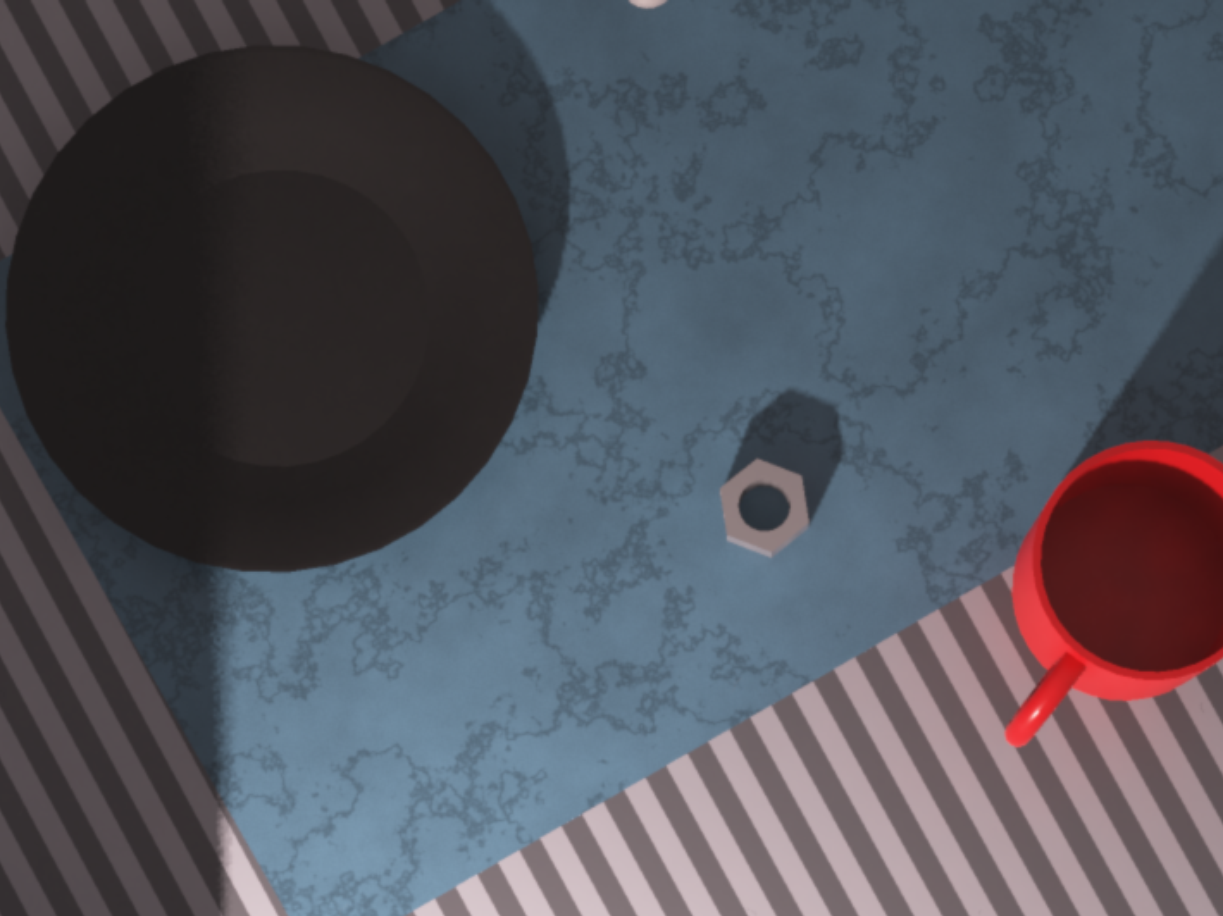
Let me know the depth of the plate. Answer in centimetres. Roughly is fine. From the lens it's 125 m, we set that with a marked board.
Roughly 125 cm. The 125 m figure must have the wrong number or unit.

